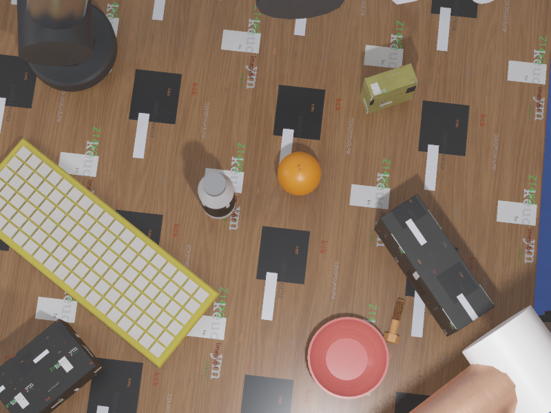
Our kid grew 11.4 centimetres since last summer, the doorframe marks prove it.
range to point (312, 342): 150.4 centimetres
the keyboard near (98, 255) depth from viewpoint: 154.6 centimetres
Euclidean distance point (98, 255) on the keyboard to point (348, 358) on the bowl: 37.3 centimetres
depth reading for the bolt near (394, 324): 153 centimetres
